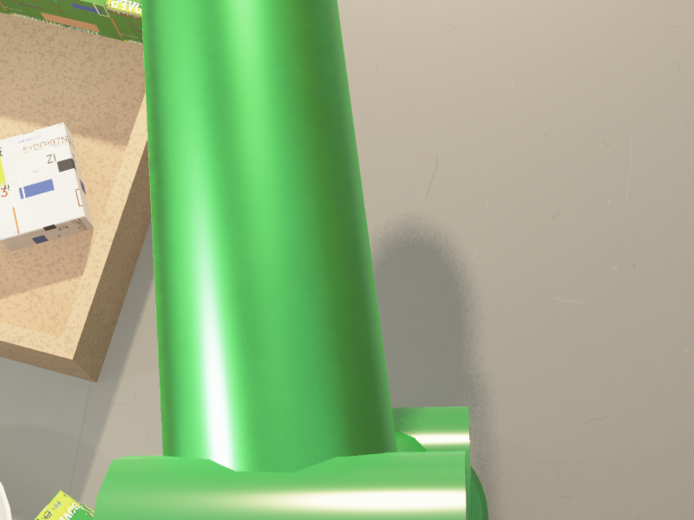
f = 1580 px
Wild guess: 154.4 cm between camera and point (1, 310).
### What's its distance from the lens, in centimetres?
121.9

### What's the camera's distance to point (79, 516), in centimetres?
99.6

